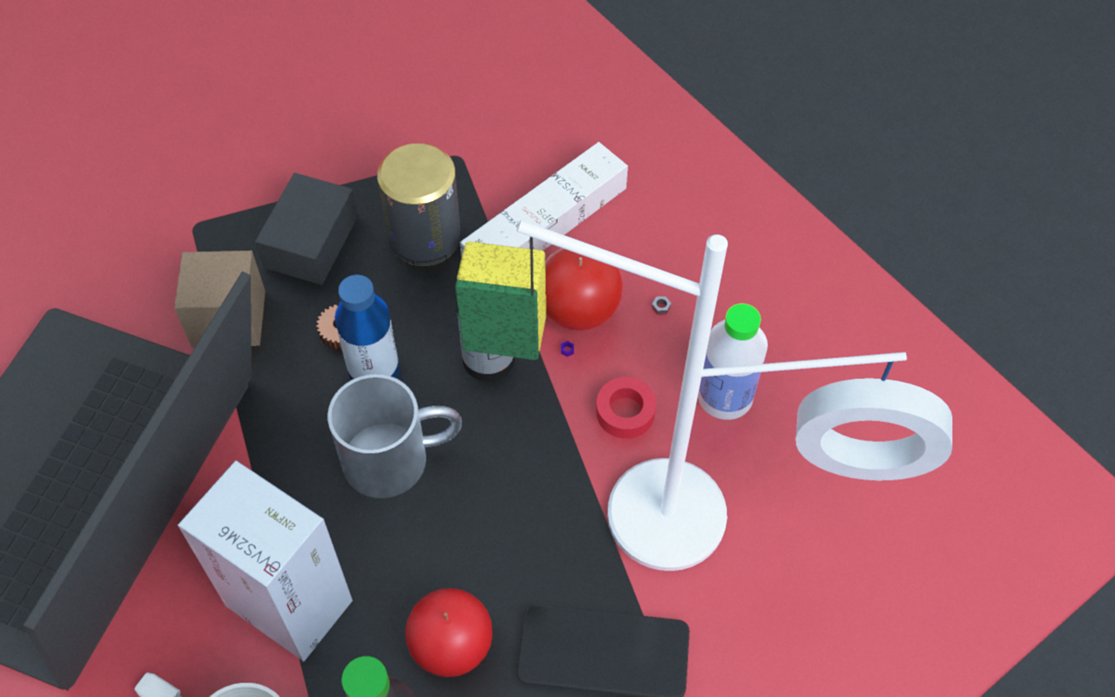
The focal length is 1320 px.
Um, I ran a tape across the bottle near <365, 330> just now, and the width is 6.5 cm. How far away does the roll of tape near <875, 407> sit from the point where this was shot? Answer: The camera is 129.3 cm from the roll of tape near <875, 407>.
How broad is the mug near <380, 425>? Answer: 14.4 cm
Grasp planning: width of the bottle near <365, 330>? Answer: From what you told me, 6.5 cm.
